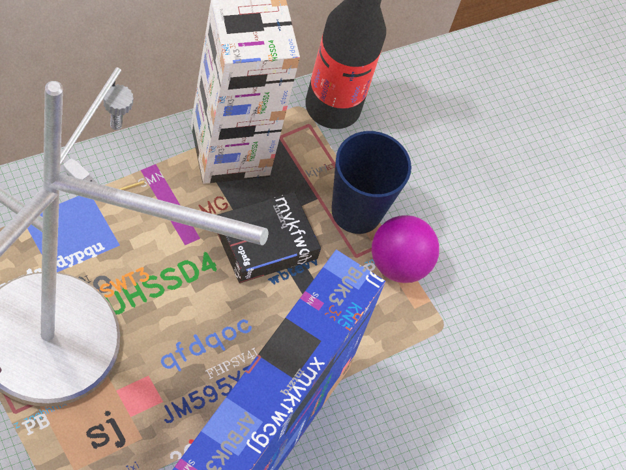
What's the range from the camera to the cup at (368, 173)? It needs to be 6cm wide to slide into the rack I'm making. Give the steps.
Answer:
Actual size ≈ 7.1 cm
Edges: (333, 179), (404, 185)
Apparent size = √((404 - 333)² + (185 - 179)²) = 71 px
Focal length ≈ 1660 px
Distance = focal length × actual size / apparent size = 1660 × 7.1 / 71 = 166.0 cm
